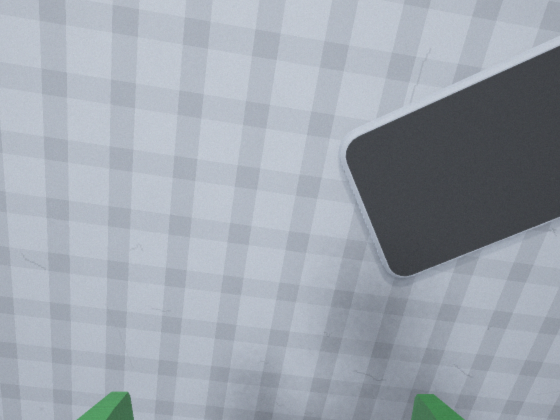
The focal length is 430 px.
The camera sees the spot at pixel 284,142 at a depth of 190 millimetres.
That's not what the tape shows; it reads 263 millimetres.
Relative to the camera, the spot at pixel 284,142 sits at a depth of 263 millimetres.
